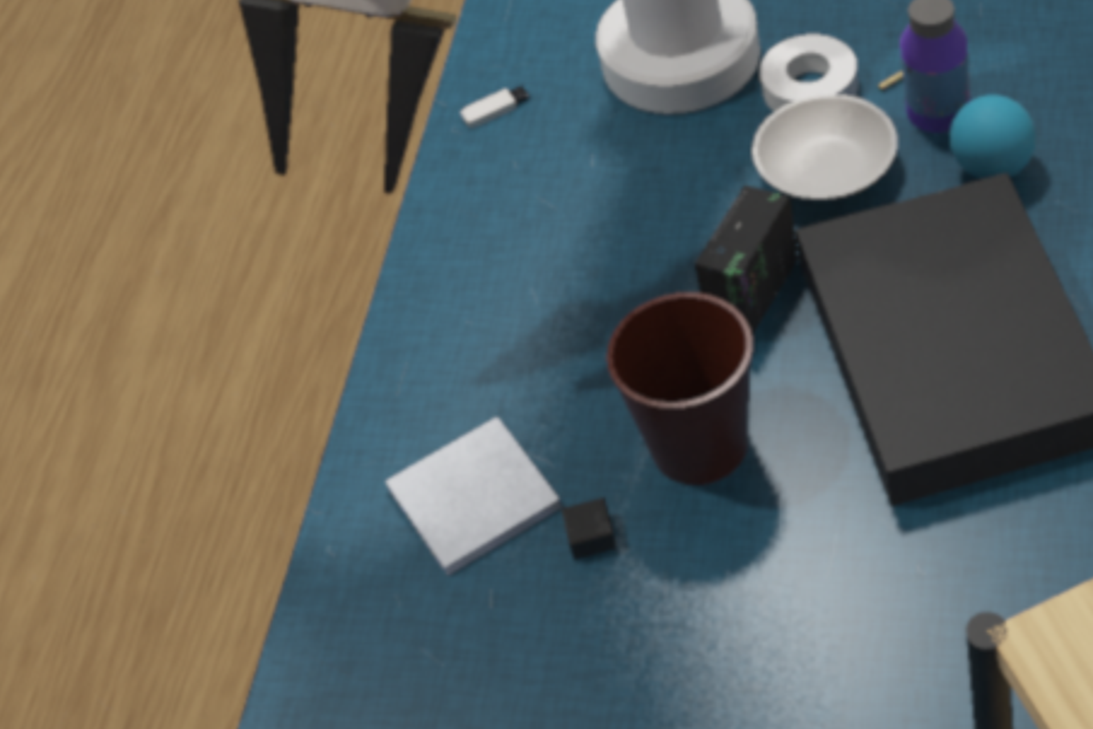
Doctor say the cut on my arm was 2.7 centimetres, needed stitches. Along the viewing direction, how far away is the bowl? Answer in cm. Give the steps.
Physical size ≈ 9.5 cm
Edges: (754, 147), (893, 147)
Apparent size = 893 - 754 = 139 px
Focal length ≈ 2190 px
Depth = focal length × physical size / apparent size = 2190 × 9.5 / 139 = 149.7 cm
